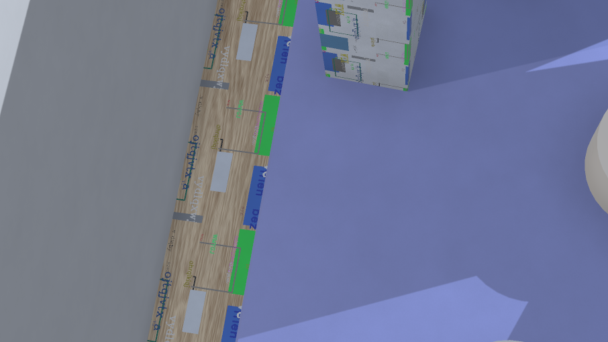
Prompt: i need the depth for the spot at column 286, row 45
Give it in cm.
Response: ~173.8 cm

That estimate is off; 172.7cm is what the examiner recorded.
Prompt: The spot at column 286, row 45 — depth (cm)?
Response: 172.7 cm

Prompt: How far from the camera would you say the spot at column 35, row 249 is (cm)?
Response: ~108.8 cm

